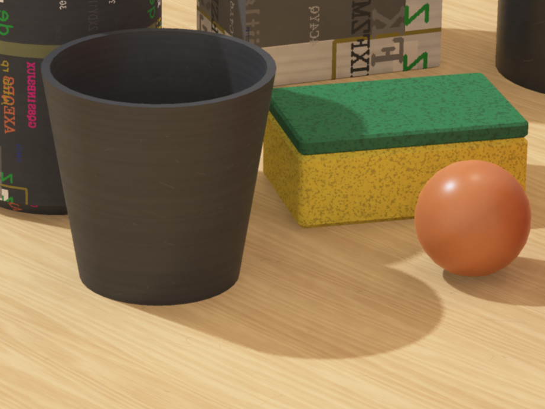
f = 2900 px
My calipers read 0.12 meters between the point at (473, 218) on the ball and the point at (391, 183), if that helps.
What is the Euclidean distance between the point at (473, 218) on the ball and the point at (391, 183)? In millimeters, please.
120mm.
